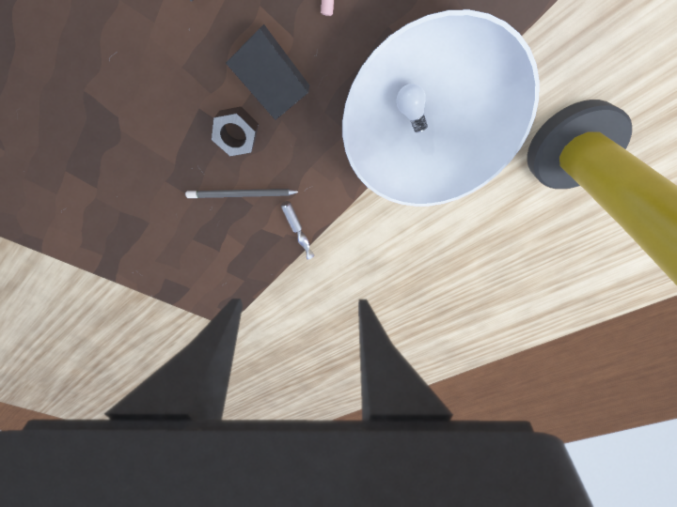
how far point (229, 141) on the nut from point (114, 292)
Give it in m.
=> 0.336
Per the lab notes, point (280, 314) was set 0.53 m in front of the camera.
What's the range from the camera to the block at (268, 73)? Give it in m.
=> 0.272
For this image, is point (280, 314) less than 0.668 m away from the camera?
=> yes
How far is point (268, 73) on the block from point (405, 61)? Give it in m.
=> 0.117
